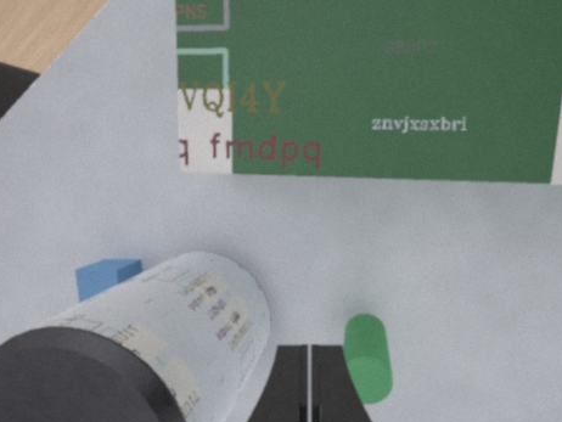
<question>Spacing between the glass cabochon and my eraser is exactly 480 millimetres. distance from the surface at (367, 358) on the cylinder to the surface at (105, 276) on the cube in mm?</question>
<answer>~137 millimetres</answer>
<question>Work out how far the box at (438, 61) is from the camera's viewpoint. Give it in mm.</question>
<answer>~131 millimetres</answer>
